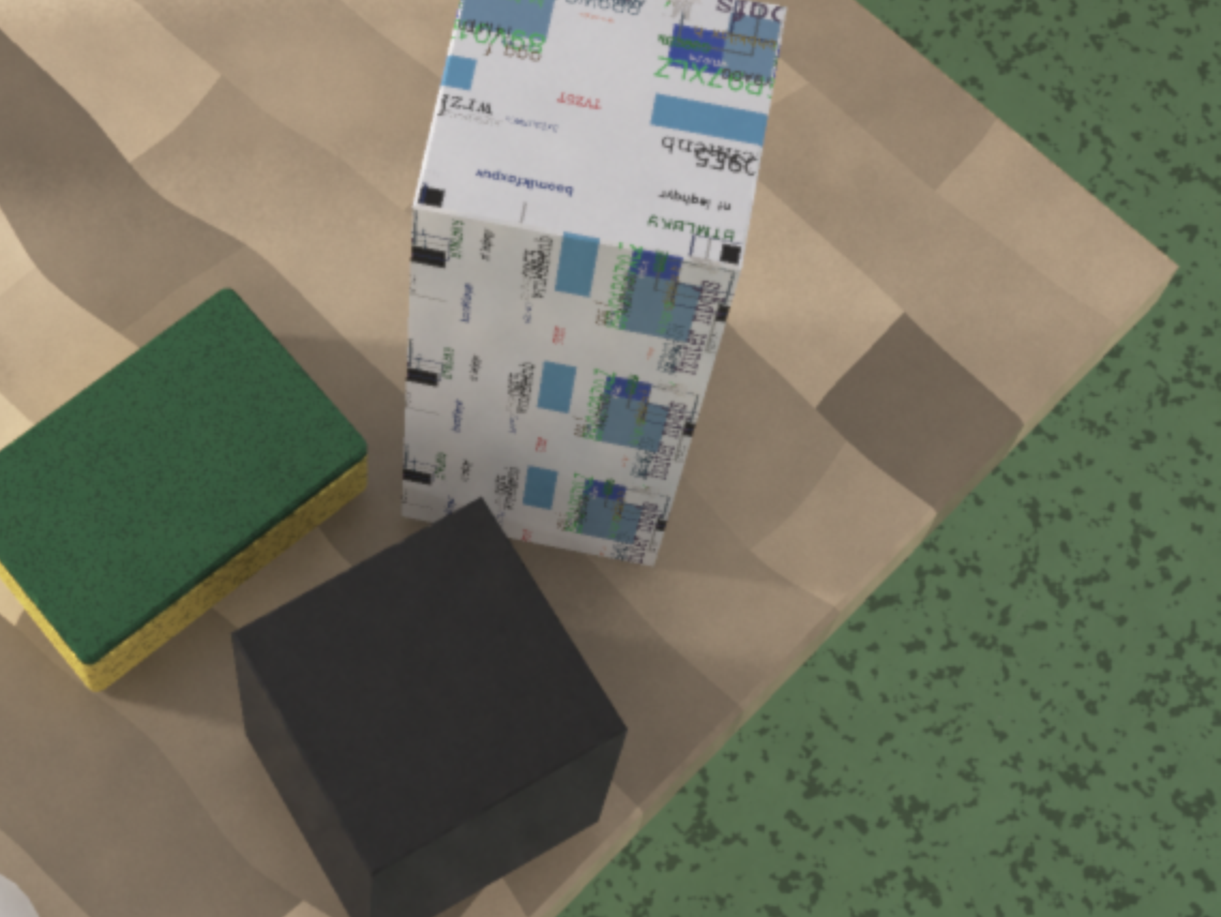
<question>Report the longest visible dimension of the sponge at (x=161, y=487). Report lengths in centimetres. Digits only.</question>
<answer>10</answer>
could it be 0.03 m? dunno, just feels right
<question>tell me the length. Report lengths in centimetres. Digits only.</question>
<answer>10</answer>
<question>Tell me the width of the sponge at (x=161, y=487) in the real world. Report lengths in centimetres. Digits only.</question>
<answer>6.8</answer>
